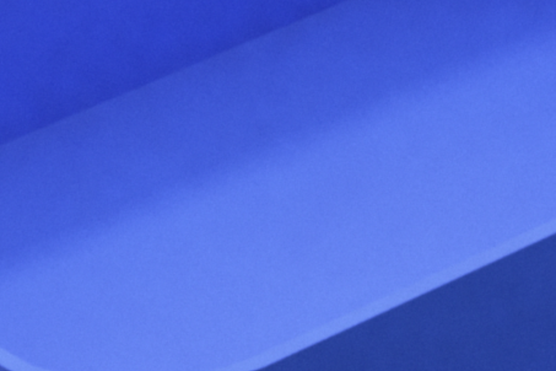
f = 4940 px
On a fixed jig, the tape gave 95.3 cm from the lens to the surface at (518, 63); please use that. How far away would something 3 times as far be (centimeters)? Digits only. 285.9
